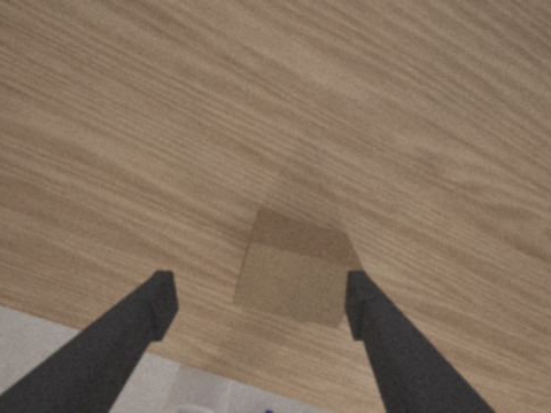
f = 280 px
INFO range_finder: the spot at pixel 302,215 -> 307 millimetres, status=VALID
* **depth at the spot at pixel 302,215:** 307 millimetres
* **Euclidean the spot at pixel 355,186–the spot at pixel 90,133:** 274 millimetres
